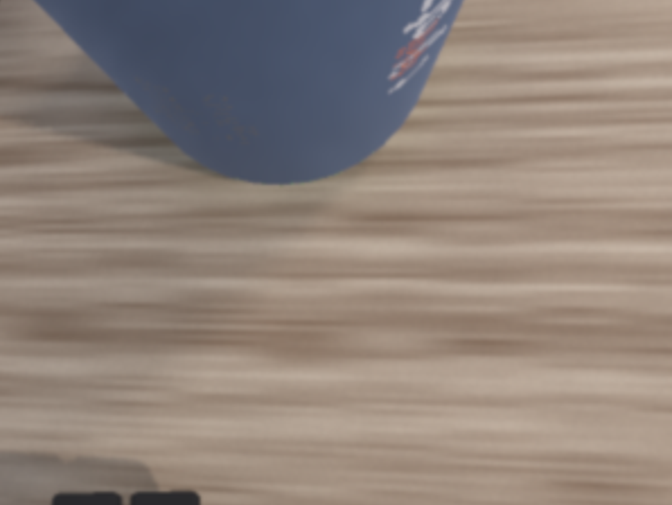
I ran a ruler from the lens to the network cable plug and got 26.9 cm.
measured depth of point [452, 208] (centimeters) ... 13.7
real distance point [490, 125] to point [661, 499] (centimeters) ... 6.3
